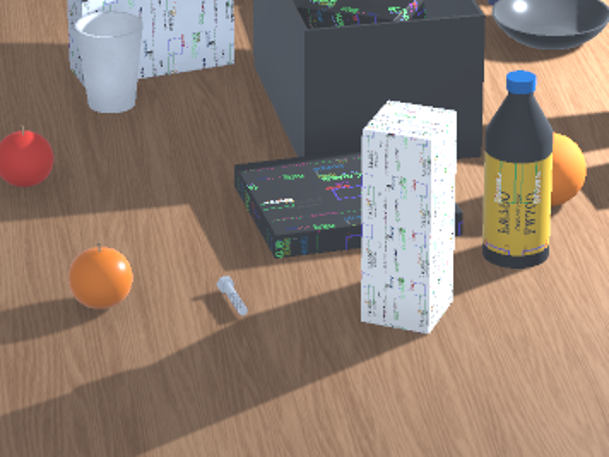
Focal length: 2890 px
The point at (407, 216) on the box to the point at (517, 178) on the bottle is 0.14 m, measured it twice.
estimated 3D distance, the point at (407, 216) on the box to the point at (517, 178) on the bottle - 0.14 m.
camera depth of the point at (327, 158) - 2.51 m.
